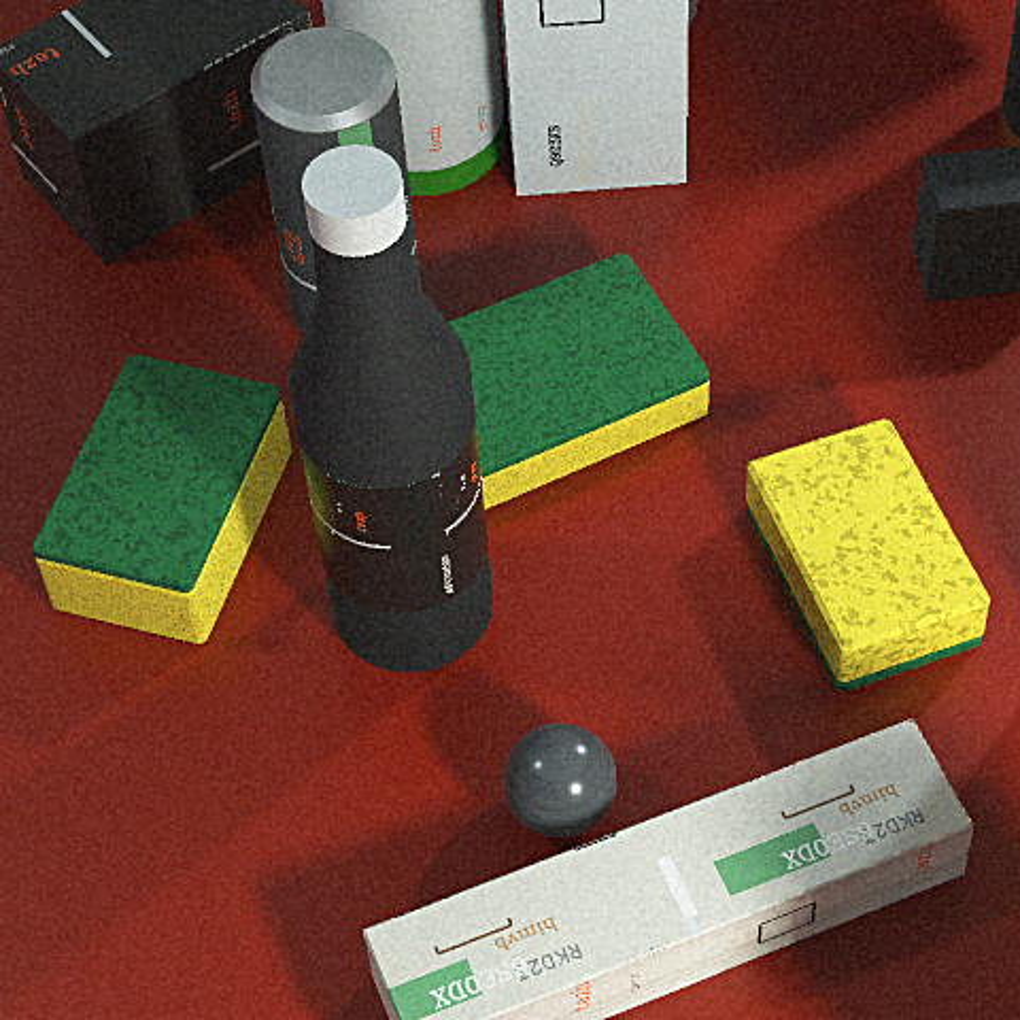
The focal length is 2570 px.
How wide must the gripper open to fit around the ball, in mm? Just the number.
38
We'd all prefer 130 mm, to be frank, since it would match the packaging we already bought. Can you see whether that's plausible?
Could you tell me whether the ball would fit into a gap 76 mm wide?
yes
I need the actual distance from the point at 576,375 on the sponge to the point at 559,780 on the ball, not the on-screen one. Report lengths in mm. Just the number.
184
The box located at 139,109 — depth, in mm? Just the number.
1008
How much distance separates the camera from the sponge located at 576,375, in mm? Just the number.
989
